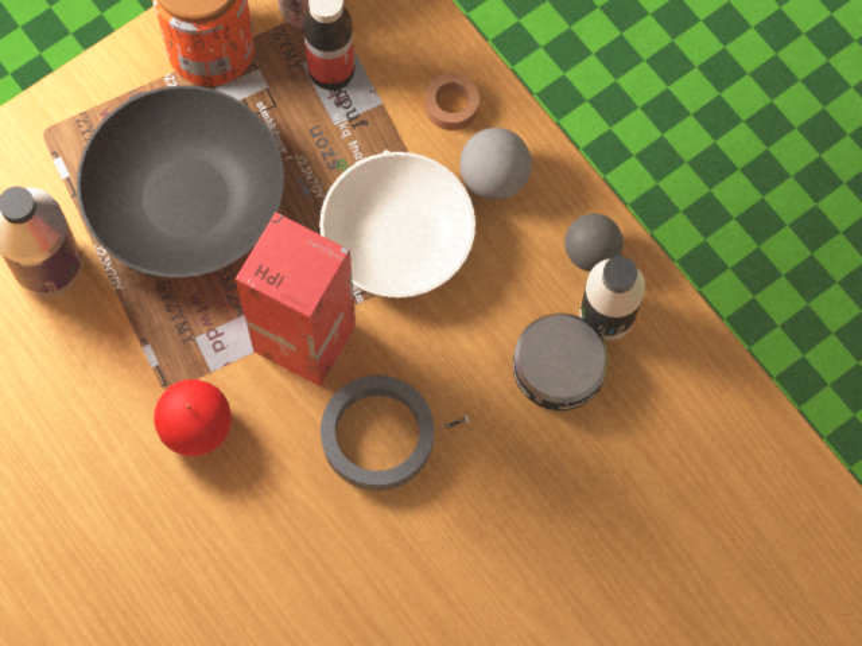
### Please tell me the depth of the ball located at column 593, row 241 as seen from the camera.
Looks like 1.78 m.

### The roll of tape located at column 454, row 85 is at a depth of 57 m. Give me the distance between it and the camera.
Roughly 1.87 m. The 57 m figure must have the wrong number or unit.

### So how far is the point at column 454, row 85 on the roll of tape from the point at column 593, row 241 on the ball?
Somewhere around 0.22 m.

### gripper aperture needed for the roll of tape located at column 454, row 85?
Around 0.05 m across.

